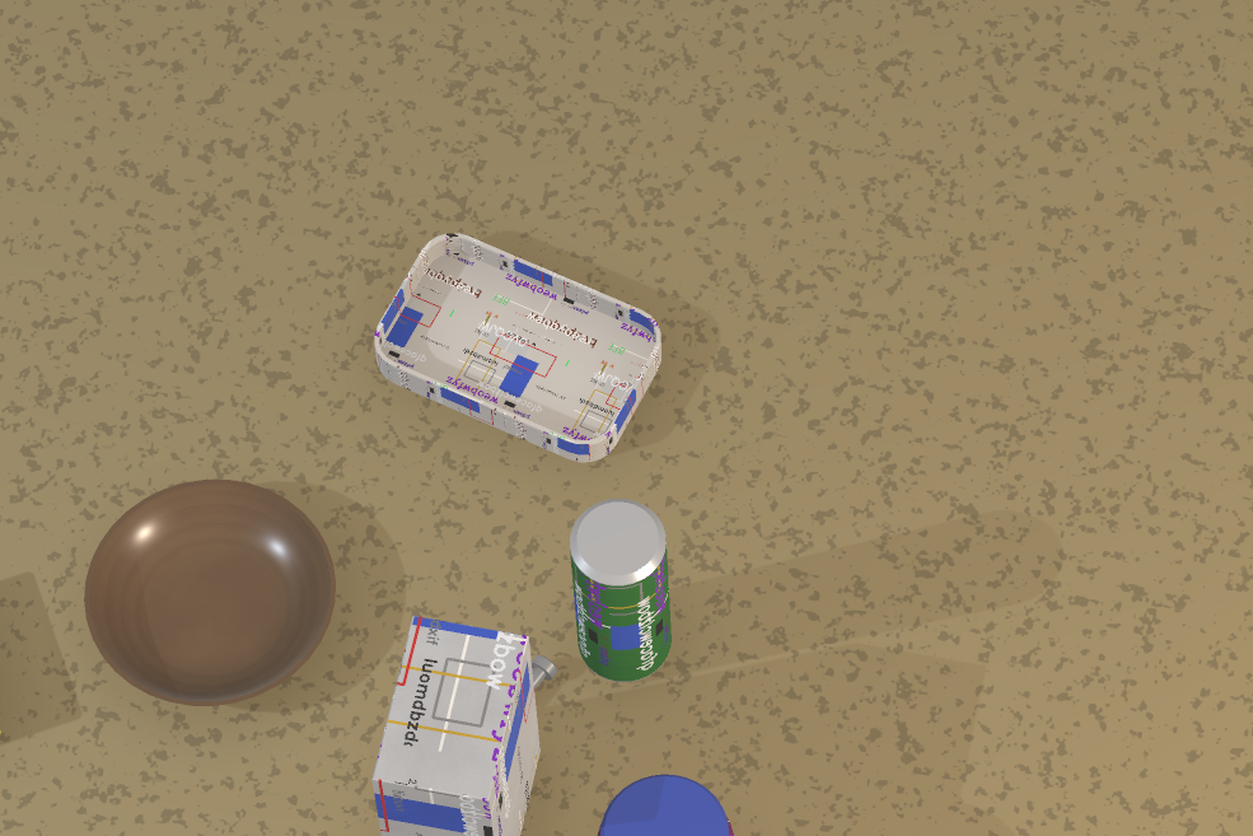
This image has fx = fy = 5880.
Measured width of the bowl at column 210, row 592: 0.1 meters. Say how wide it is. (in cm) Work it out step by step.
Real size ≈ 10.0 cm (given)
Answer: 10.0 cm
